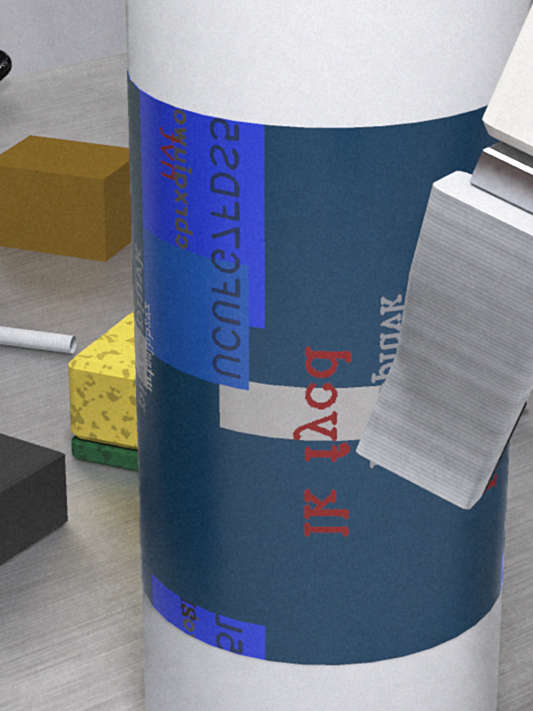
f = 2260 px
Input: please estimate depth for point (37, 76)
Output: 93.8 cm
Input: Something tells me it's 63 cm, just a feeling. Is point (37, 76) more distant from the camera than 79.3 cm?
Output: yes
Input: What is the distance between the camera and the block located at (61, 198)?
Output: 74.3 cm
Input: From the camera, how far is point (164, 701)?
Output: 46.7 cm
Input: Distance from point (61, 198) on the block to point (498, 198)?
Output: 43.4 cm
